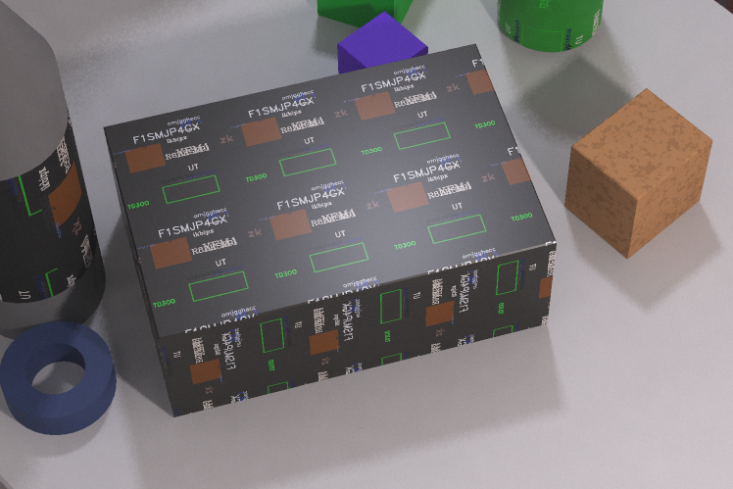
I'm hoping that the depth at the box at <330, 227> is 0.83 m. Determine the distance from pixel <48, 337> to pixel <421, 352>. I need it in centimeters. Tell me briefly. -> Roughly 20.4 cm in a straight line.
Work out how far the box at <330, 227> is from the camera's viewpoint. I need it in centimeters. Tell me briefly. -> I'd say 102.4 cm.
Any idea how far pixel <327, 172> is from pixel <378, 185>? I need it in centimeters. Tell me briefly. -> Close to 2.9 cm.
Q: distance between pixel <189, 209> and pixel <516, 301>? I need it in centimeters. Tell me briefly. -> The distance is about 18.4 cm.
